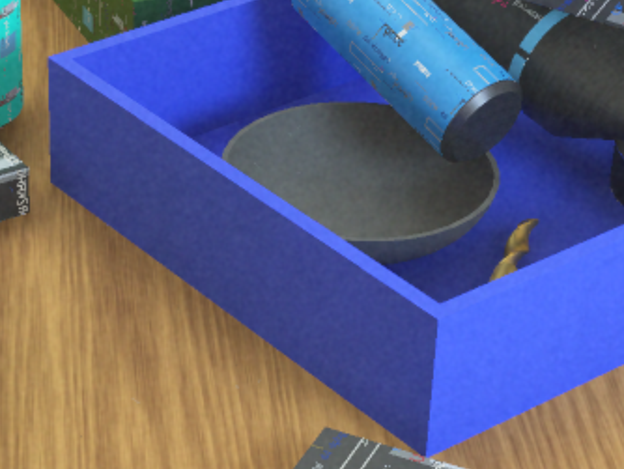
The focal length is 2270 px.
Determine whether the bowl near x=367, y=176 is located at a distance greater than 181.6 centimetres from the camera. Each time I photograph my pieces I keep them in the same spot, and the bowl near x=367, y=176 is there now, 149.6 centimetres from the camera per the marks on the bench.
no
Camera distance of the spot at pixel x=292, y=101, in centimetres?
159.6 centimetres
